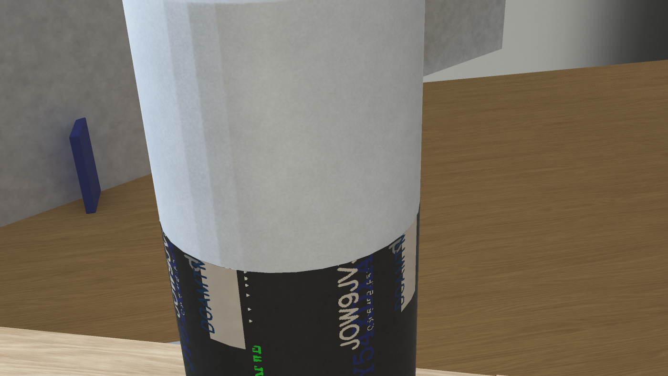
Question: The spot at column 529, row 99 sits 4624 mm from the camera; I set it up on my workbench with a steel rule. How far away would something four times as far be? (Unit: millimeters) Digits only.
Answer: 18496

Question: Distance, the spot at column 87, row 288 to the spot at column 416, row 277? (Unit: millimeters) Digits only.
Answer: 2887

